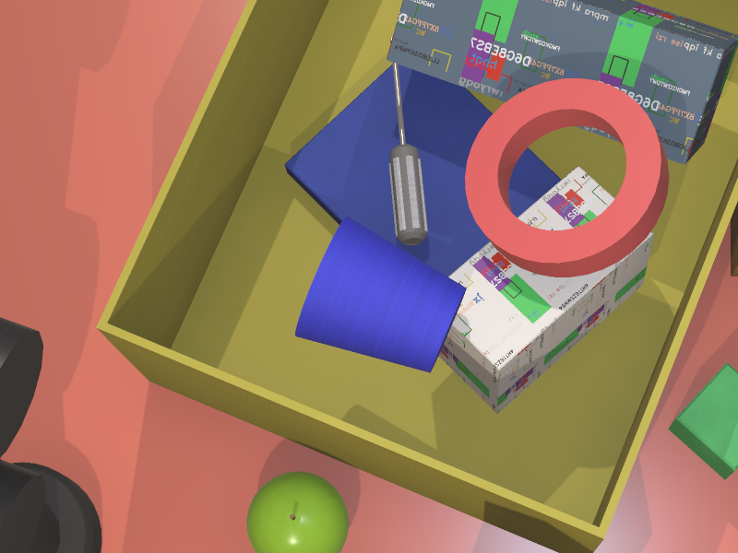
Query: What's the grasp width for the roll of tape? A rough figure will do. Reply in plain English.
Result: About 0.11 metres.
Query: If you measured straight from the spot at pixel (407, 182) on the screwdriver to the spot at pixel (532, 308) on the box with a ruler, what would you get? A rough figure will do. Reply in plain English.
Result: Close to 0.14 metres.
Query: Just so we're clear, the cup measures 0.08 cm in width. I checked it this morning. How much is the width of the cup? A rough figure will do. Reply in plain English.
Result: That 0.08 cm doesn't fit this picture. I'd estimate 0.08 metres.
